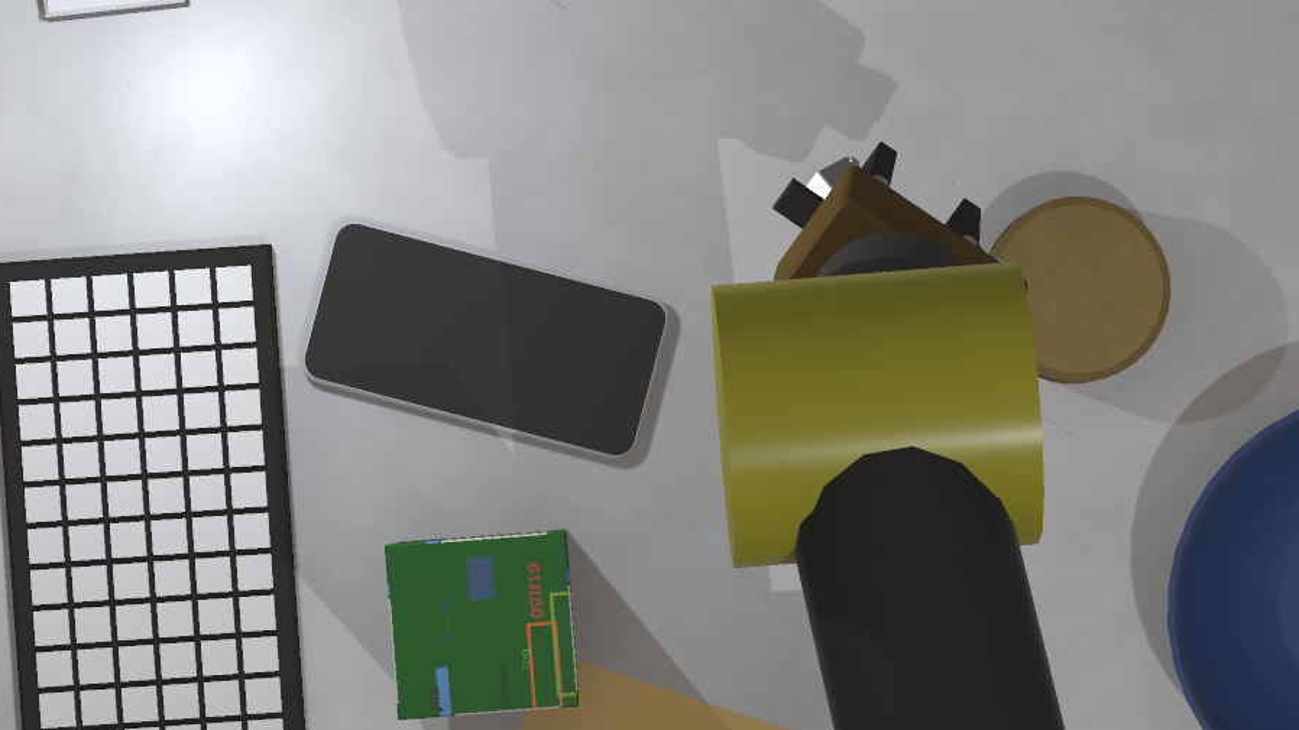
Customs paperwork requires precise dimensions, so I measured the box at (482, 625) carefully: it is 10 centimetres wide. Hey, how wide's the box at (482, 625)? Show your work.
True span ≈ 10.0 cm (as stated)
So the width is 10.0 cm.
